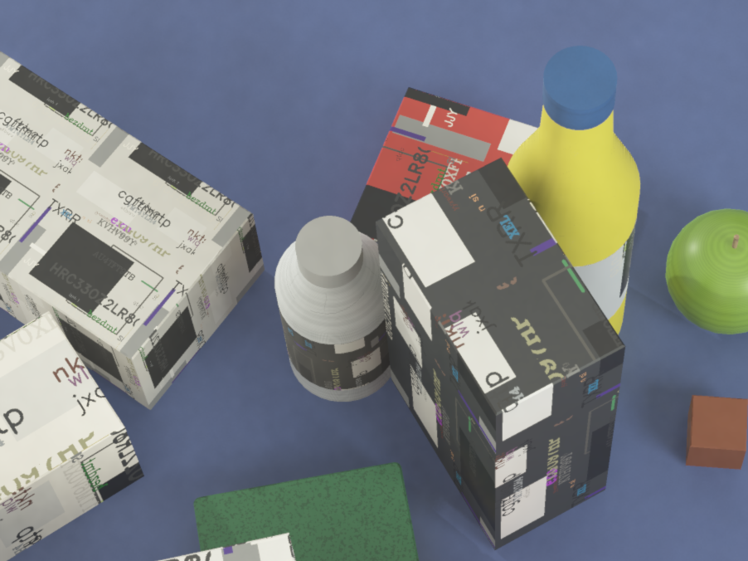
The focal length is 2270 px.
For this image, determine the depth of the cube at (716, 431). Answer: 107.5 cm
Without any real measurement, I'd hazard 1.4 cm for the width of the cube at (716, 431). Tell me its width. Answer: 2.8 cm
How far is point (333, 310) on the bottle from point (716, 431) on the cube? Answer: 19.3 cm
